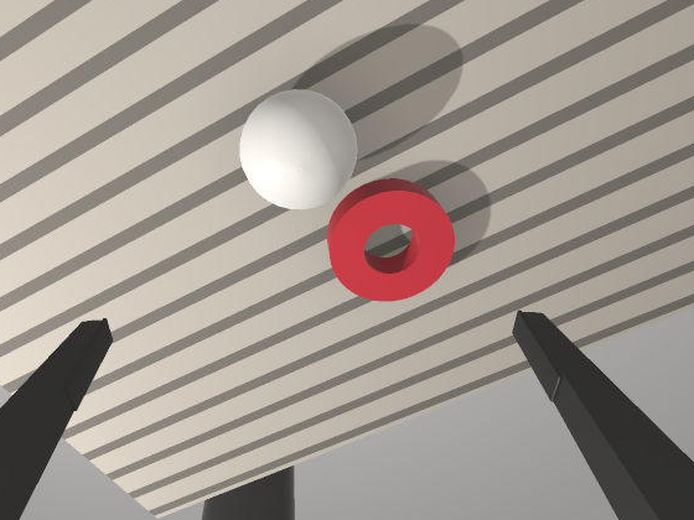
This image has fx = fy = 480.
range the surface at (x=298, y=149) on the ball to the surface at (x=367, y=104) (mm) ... 67
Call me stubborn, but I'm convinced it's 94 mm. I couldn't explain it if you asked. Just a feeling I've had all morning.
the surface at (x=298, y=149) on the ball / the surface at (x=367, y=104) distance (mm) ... 67
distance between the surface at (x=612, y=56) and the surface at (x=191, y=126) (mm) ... 221
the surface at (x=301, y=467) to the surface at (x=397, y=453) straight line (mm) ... 345
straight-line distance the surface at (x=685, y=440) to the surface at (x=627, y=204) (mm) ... 1994
